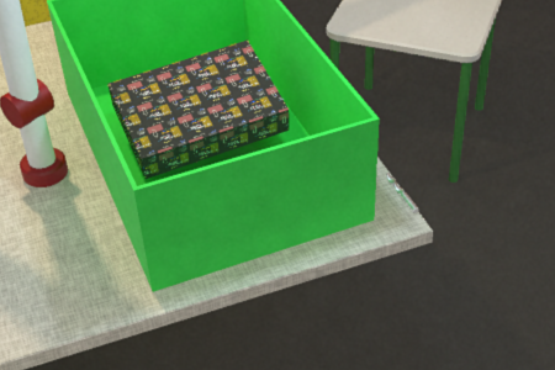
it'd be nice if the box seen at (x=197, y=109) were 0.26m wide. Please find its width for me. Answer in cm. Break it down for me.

Distance from the camera ≈ 165.6 cm
Edge pixels: (124, 132), (271, 82)
Apparent span = sqrt((271 - 124)^2 + (132 - 82)^2) = 155 px
Focal length ≈ 930 px
Actual span = distance from the camera * apparent span / focal length = 165.6 * 155 / 930 = 27.6 cm
